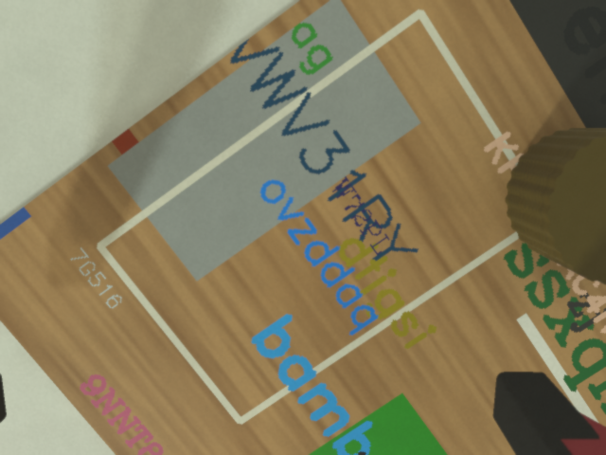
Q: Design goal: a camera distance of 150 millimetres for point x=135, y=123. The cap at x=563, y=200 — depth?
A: Approximately 103 millimetres
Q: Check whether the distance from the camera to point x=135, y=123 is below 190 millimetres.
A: Yes
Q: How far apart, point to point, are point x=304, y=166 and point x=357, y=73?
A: Approximately 23 millimetres
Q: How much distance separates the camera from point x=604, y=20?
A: Approximately 118 millimetres
